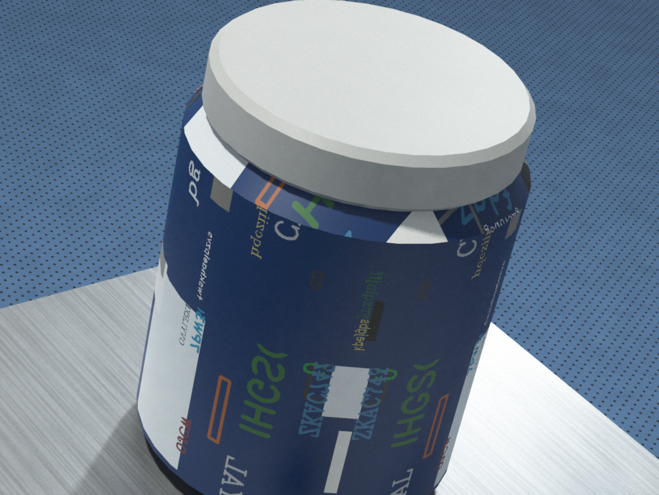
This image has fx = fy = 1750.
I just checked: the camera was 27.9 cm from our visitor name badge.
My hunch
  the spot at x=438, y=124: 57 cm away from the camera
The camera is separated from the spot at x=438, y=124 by 40 cm.
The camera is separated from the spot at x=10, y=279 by 272 cm.
